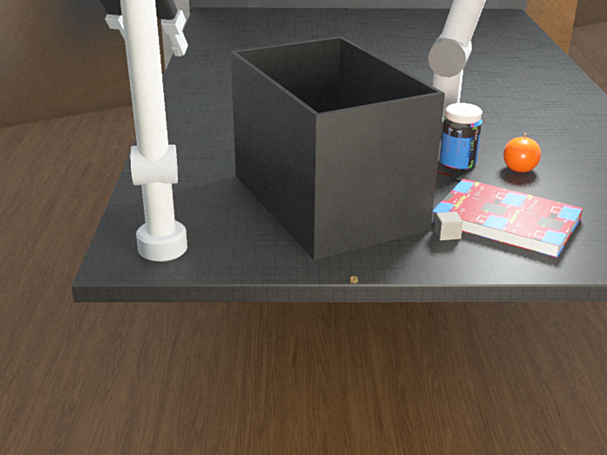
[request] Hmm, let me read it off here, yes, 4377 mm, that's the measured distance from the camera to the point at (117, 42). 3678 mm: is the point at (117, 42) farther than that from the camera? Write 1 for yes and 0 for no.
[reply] 1
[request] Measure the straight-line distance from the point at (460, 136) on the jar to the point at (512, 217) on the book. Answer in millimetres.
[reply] roughly 280 mm
